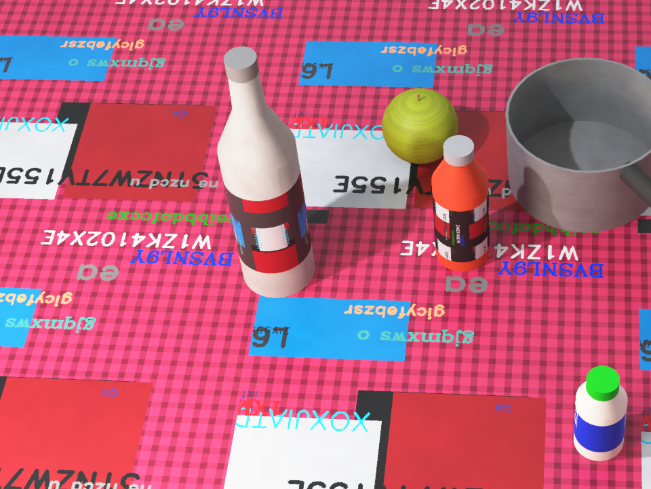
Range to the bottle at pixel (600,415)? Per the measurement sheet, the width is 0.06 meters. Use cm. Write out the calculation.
True size ≈ 6.0 cm (your figure)
Edges: (575, 411), (626, 415)
Apparent size = sqrt((626 - 575)^2 + (415 - 411)^2) = 51 px
Focal length ≈ 1540 px
Depth = focal length * true size / apparent size = 1540 * 6.0 / 51 = 181.2 cm
